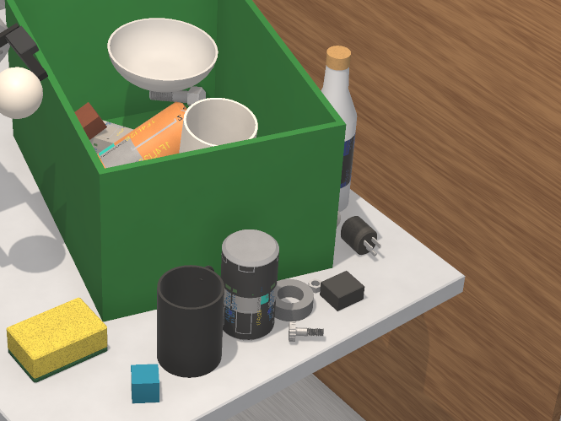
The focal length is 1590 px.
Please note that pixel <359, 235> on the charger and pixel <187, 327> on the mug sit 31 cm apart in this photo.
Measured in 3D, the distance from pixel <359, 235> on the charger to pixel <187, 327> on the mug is 31 cm.
